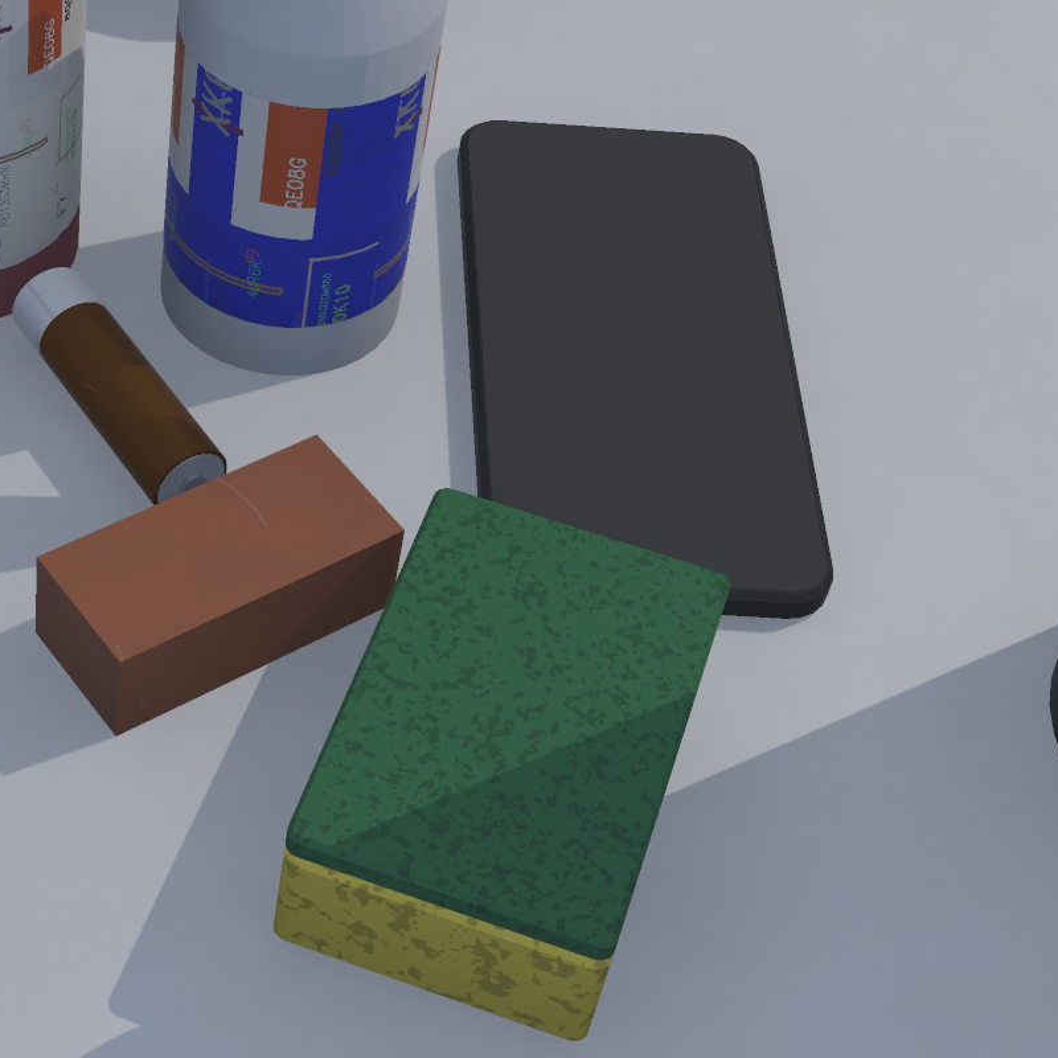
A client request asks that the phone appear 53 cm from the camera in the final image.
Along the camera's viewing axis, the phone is 58.4 cm out.
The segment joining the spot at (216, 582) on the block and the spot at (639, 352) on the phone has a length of 13.3 cm.
